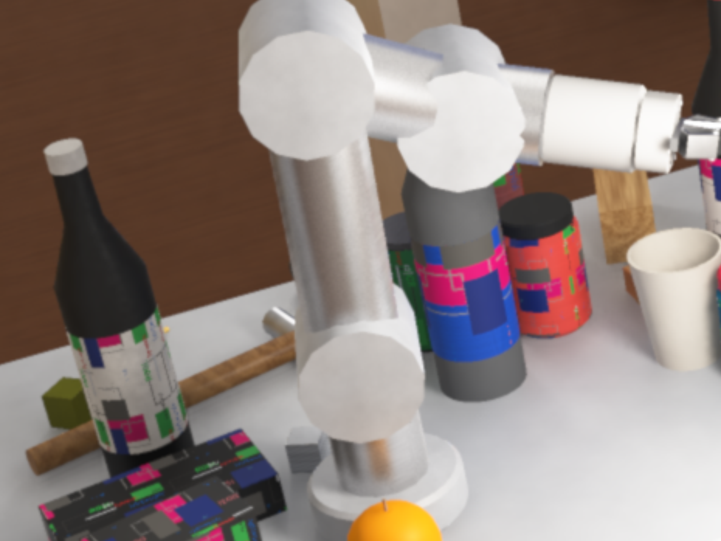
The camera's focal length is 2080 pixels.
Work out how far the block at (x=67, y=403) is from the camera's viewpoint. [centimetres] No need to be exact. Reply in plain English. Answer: Roughly 184 cm from the viewpoint.
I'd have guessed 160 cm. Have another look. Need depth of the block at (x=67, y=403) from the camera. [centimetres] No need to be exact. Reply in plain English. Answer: Maybe 184 cm.
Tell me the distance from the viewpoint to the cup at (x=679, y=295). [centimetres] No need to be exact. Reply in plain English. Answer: Maybe 169 cm.
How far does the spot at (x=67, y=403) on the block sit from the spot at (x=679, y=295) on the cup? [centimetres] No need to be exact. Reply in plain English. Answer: Estimated: 55 cm.
